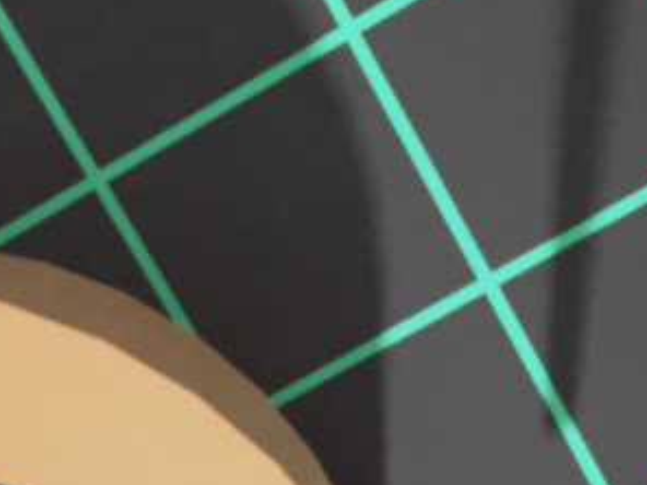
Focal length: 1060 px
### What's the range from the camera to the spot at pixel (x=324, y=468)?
Approximately 11.8cm.

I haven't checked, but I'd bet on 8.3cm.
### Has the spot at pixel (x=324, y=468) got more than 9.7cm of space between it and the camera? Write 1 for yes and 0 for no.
1

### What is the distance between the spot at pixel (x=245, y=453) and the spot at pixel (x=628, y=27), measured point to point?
They're about 6cm apart.

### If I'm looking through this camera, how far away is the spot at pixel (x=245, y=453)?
Roughly 9.2cm.

